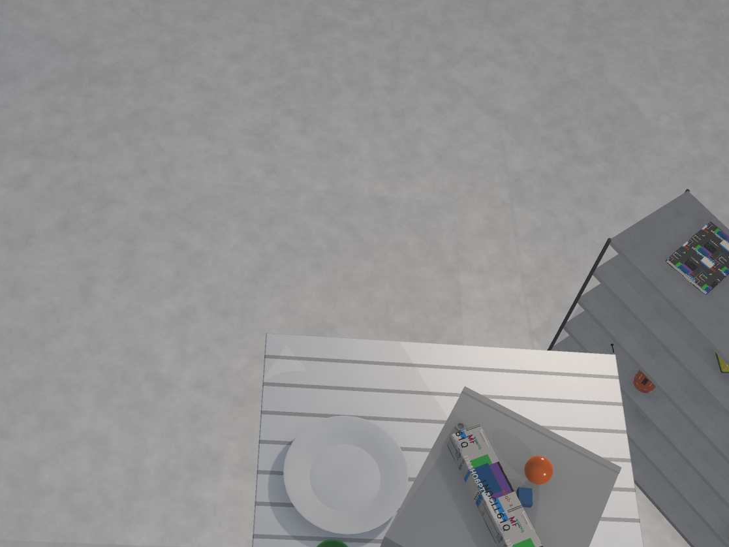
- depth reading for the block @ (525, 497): 1.42 m
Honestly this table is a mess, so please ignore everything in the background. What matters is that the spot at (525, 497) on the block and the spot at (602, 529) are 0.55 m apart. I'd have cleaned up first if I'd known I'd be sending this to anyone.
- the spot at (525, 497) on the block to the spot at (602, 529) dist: 0.55 m
